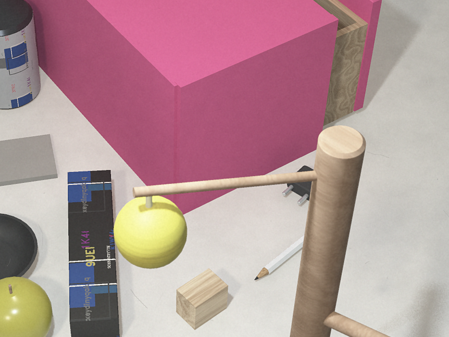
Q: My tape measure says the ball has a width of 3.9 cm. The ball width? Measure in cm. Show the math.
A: Real span = 3.9 cm, as given
So the width is 3.9 cm.
